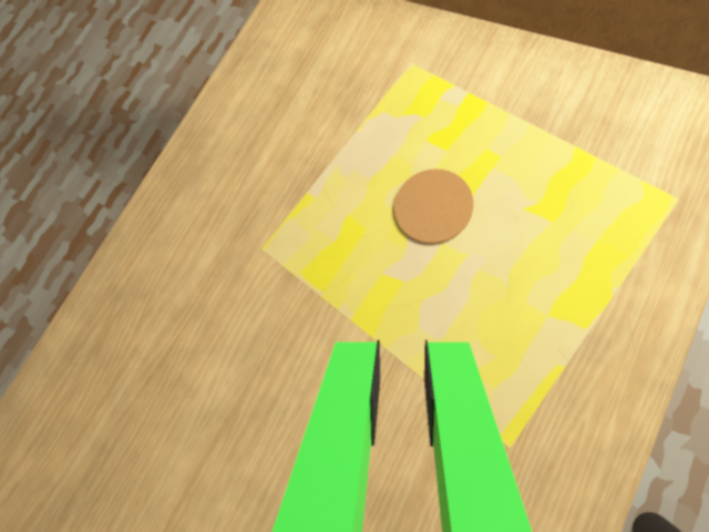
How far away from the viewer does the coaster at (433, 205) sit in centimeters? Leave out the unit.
40.6
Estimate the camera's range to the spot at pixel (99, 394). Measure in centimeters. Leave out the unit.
47.3
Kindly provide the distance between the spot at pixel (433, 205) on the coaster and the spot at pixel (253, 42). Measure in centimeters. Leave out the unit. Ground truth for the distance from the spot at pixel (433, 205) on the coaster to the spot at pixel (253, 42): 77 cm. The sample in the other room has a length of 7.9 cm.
77
